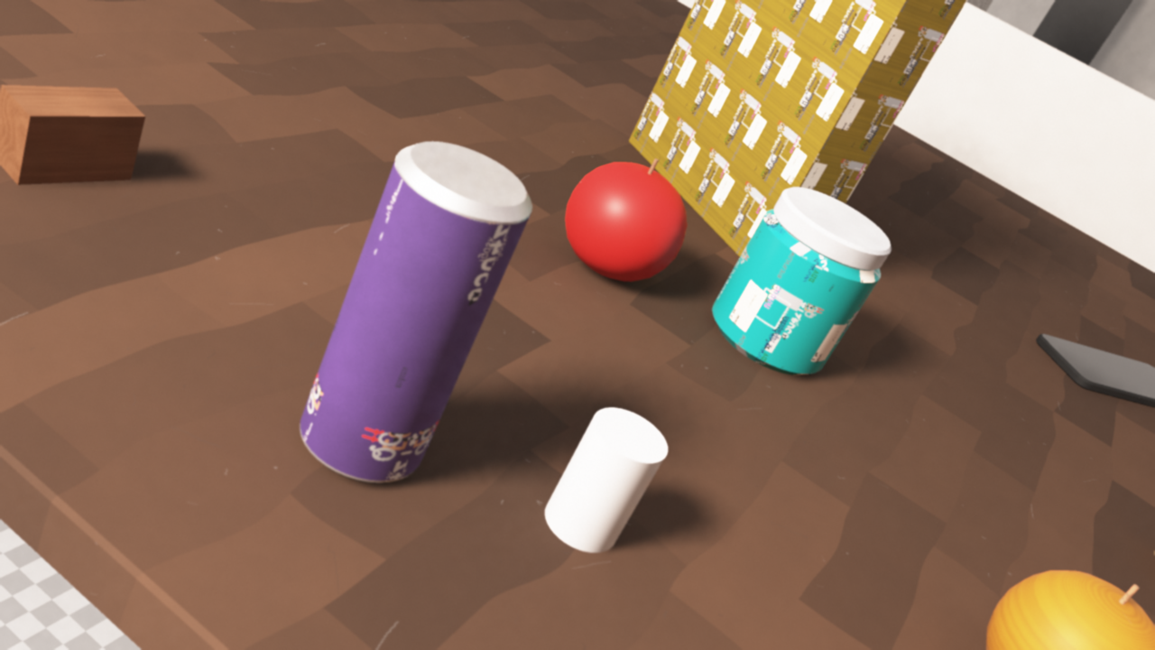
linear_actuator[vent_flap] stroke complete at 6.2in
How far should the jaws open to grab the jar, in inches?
approximately 3.1in

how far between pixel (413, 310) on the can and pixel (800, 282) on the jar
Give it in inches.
approximately 12.6in

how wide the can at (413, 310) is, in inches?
approximately 2in

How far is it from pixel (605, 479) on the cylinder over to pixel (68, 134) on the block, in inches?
approximately 12.1in

